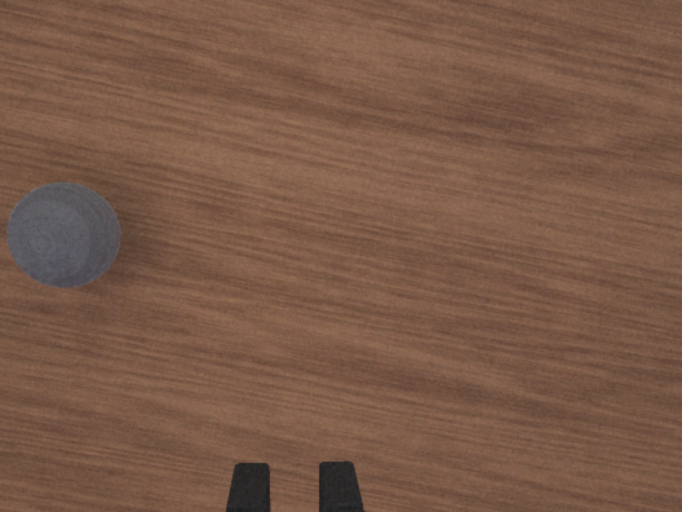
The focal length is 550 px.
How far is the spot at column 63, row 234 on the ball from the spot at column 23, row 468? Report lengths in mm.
125 millimeters.
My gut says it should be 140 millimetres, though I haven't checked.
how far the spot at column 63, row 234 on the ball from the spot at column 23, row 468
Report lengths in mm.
125 millimeters.
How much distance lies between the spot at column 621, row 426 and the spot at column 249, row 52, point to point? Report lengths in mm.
228 millimeters.
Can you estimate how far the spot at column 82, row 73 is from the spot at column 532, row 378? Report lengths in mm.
227 millimeters.
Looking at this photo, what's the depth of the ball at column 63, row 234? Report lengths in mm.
183 millimeters.
